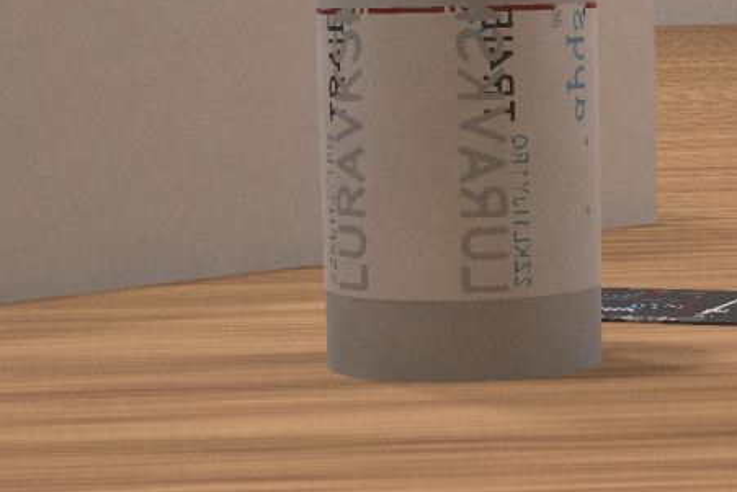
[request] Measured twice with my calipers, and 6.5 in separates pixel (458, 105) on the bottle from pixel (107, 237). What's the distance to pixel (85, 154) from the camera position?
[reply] 22 in
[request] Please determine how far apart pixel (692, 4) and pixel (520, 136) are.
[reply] 124.4 in
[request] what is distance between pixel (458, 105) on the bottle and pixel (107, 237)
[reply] 6.5 in
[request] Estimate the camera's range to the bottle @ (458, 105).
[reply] 16.4 in
